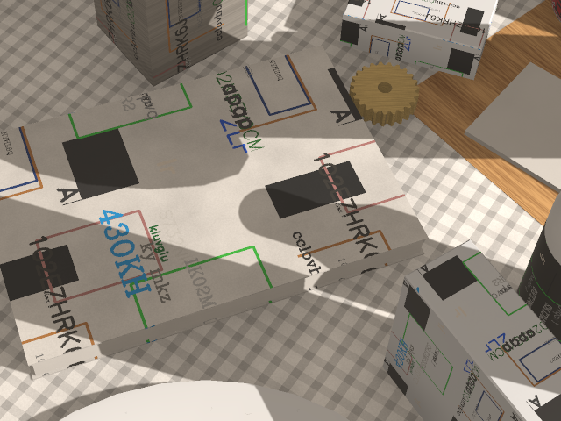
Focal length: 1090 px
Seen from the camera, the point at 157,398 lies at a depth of 54 cm.
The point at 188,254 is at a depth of 58.5 cm.
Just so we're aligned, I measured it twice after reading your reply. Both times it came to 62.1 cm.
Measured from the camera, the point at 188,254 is 62.1 cm away.
